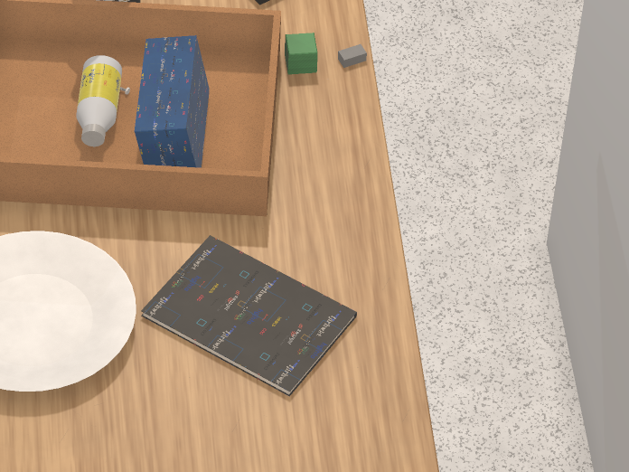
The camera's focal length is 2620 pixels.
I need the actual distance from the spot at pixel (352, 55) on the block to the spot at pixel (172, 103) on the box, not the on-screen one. 0.31 m
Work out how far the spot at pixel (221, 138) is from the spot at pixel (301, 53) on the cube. 0.17 m
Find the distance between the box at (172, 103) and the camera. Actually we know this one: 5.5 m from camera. 5.5 m
